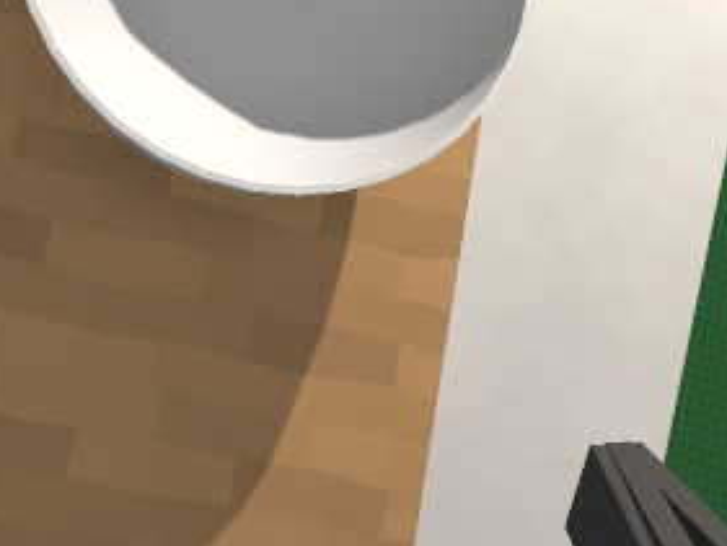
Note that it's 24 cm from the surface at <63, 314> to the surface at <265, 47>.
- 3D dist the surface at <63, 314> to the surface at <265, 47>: 24 cm
